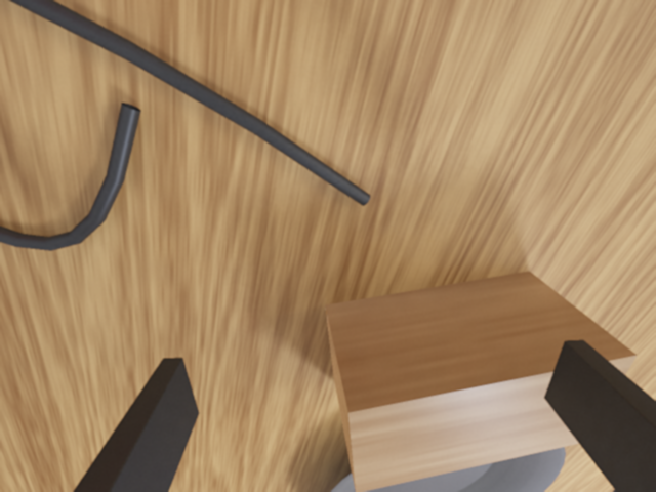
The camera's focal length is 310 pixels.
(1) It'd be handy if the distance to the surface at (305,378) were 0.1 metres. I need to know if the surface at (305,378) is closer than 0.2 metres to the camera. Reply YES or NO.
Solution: YES.
